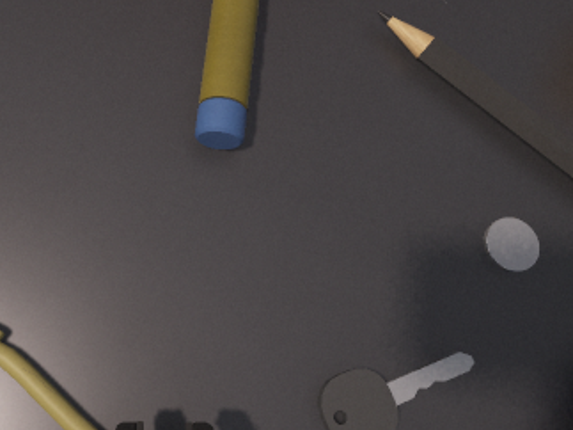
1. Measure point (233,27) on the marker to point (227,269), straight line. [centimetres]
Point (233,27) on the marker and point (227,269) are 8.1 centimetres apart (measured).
8.1 centimetres.
